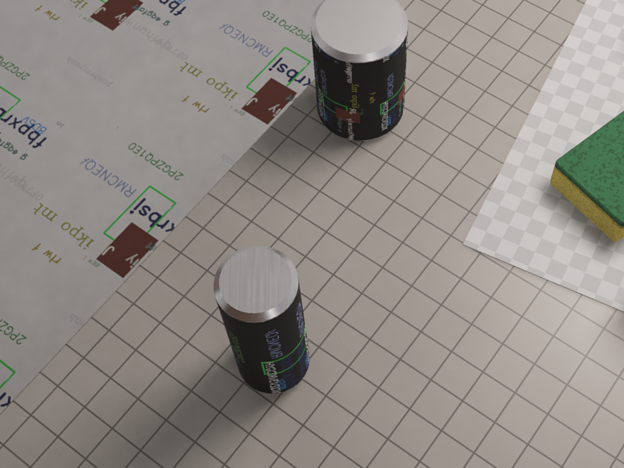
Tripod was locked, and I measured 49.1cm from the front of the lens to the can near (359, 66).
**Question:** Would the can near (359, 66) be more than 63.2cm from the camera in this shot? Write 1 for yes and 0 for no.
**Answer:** 0

